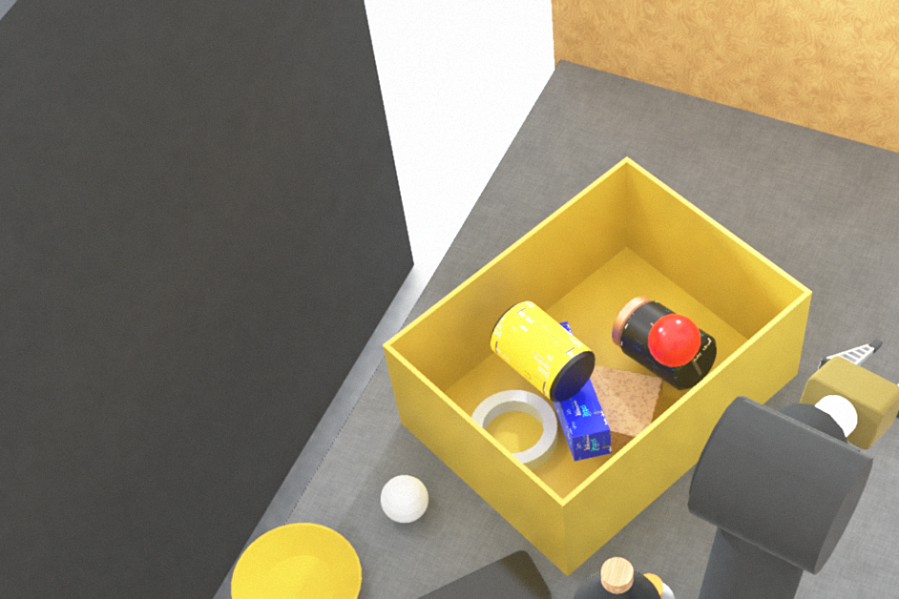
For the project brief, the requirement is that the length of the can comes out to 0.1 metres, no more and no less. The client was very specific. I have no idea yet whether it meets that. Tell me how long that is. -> 0.13 metres
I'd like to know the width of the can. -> 0.07 metres
